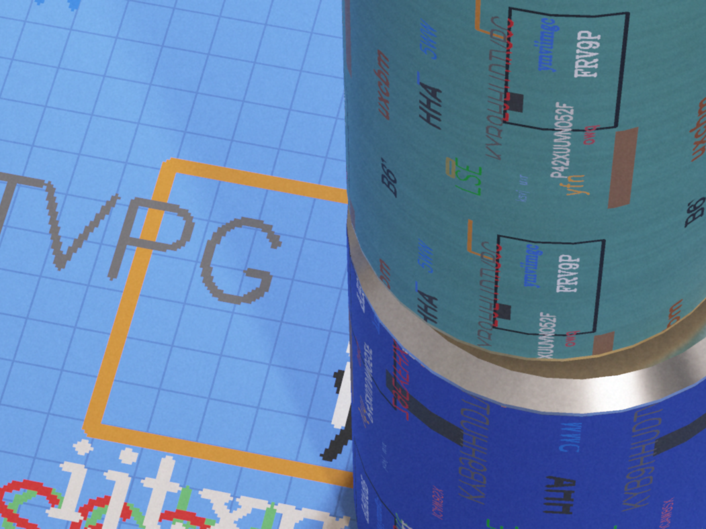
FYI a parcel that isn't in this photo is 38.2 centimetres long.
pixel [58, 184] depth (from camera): 66 centimetres
